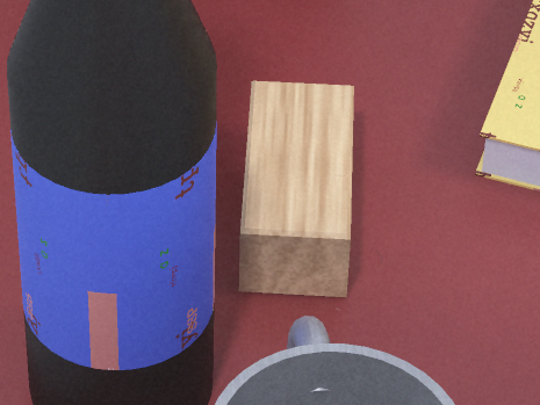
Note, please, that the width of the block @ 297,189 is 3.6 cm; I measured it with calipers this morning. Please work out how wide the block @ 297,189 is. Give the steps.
Physical span ~ 3.6 cm (your figure)
No estimate is needed, so the answer is 3.6 cm.
